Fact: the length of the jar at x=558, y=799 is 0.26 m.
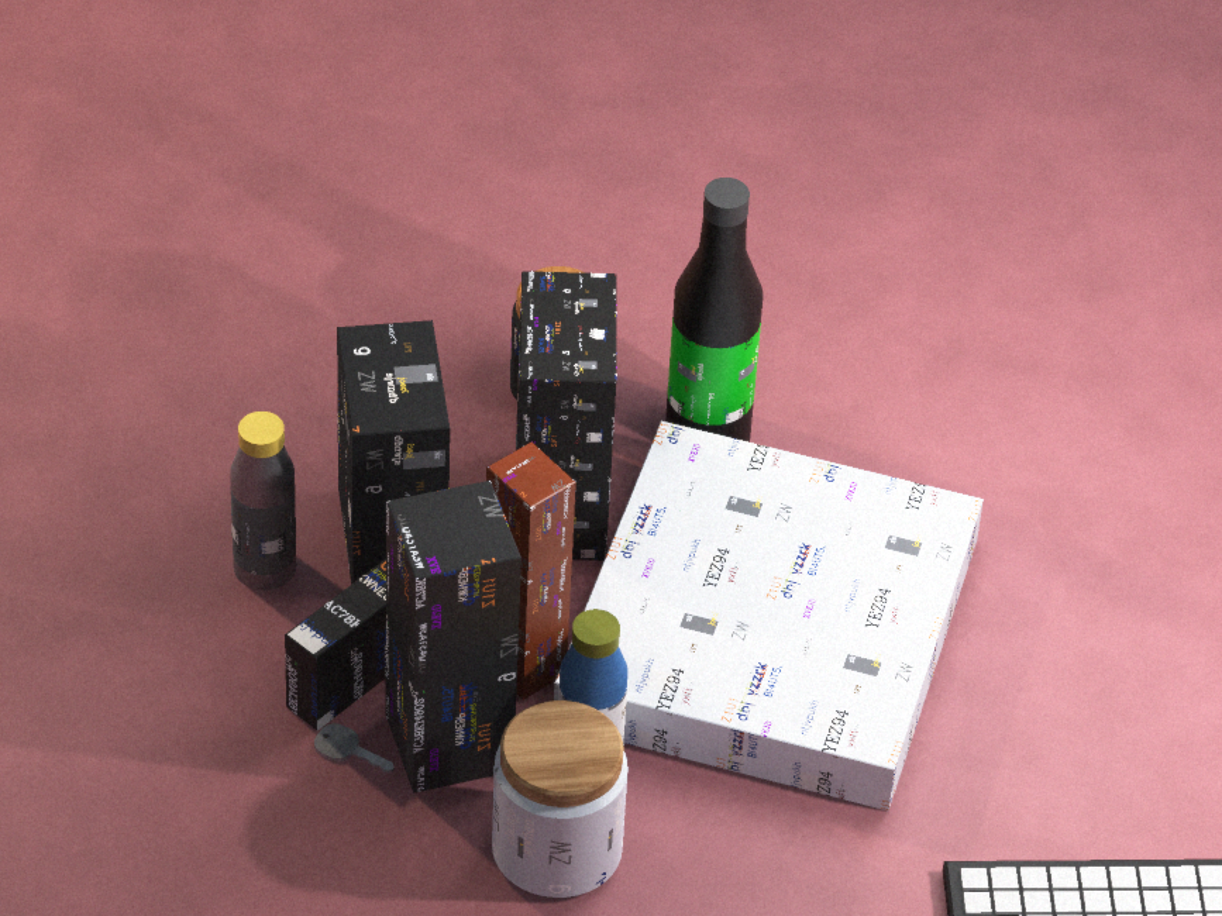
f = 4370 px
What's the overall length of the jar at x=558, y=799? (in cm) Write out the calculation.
Real size ≈ 26.0 cm (given)
Answer: 26.0 cm
